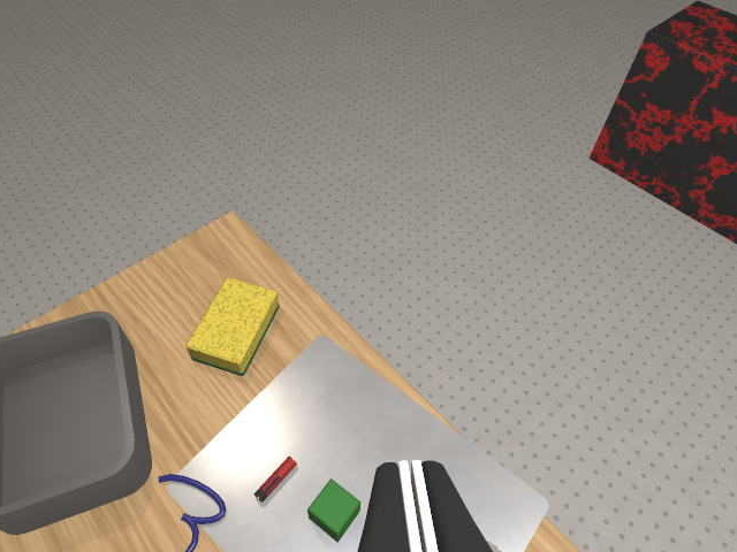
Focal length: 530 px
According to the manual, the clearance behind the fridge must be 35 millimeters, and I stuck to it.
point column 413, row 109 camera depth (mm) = 2188
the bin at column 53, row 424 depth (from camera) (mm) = 498
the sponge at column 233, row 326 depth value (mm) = 543
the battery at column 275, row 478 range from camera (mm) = 468
